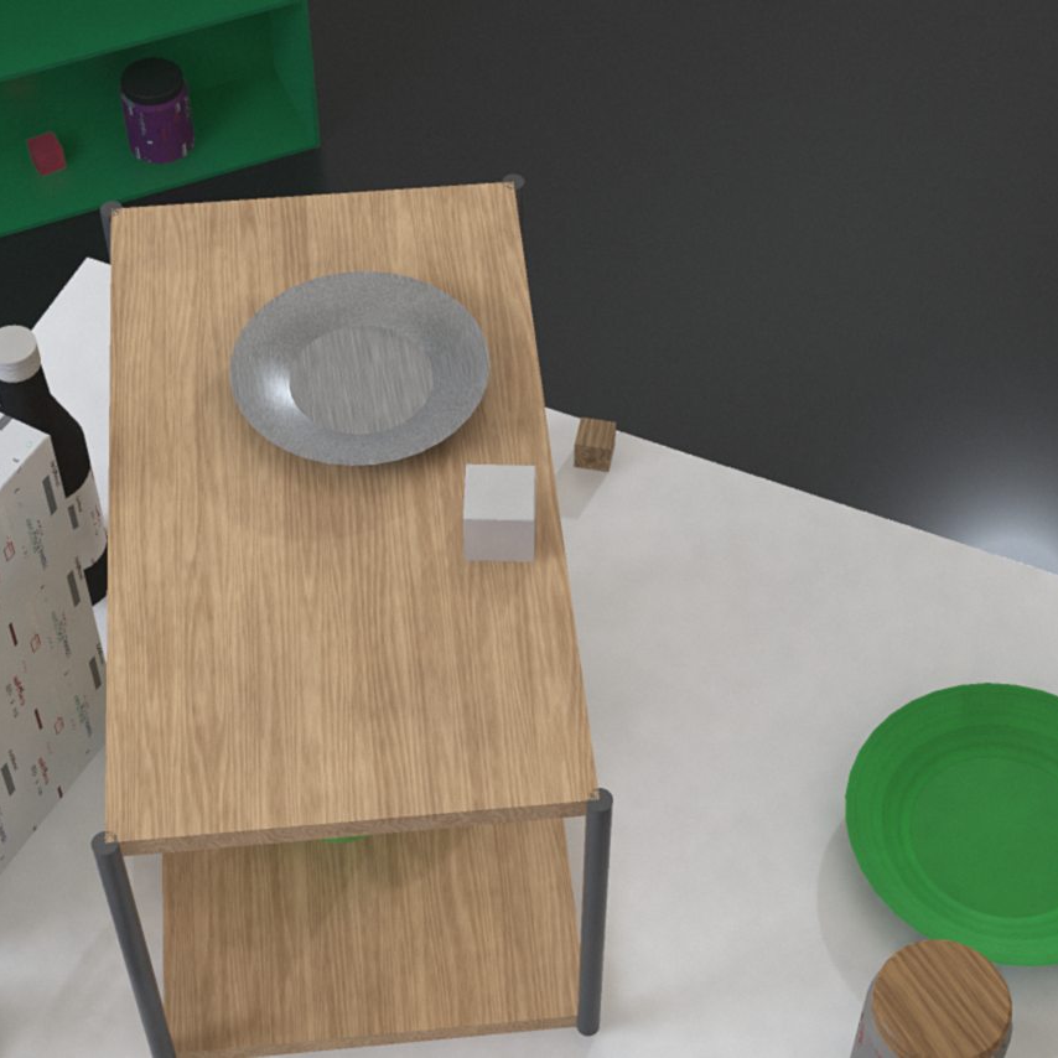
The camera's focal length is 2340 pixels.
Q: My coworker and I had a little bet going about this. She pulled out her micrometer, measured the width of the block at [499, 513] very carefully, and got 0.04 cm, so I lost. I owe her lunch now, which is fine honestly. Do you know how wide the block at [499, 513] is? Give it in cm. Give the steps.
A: 0.04 cm can't be right, so I'll go by the picture.
Distance from the camera ≈ 123.2 cm
Edges: (463, 512), (534, 513)
Apparent size = sqrt((534 - 463)^2 + (513 - 512)^2) = 71 px
Real size = distance from the camera * apparent size / focal length = 123.2 * 71 / 2340 = 3.7 cm
